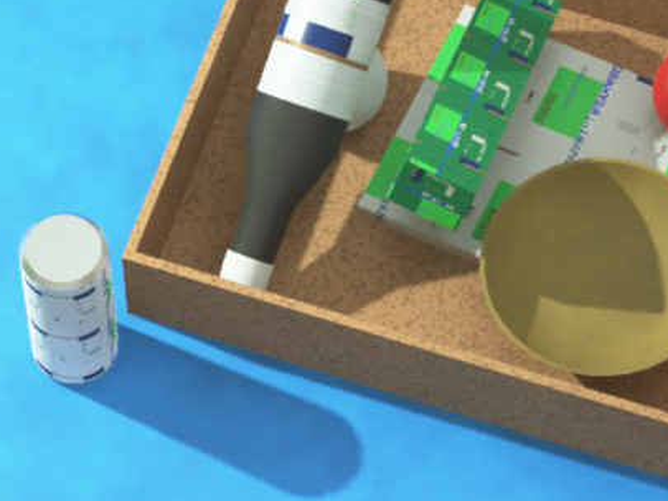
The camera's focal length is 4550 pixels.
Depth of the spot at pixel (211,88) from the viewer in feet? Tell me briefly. Depth: 9.3 ft.
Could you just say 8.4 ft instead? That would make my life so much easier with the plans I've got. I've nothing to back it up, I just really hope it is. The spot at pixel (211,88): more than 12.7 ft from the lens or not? No.
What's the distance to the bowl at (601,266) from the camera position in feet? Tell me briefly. Depth: 9.2 ft.
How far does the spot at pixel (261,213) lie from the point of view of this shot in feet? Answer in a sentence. I'd estimate 9.1 ft.
